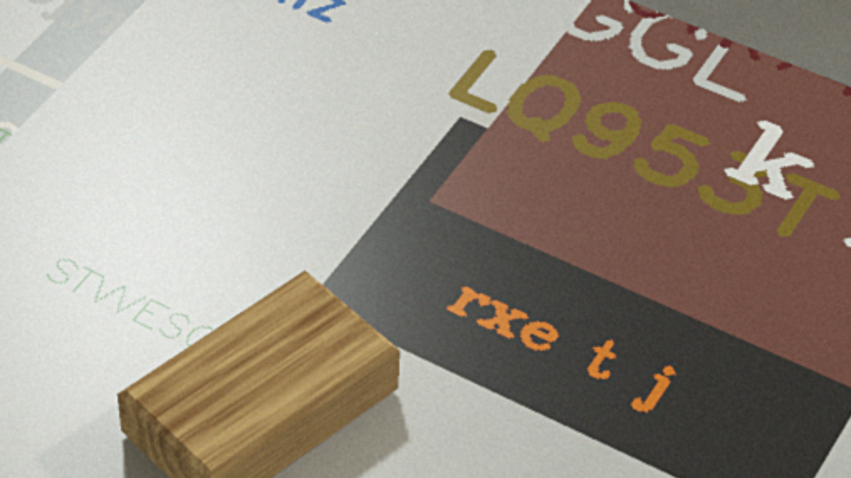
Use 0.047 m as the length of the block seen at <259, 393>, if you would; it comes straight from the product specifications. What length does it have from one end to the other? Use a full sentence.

The true length of the block seen at <259, 393>, not its pixel size, is 0.047 m.

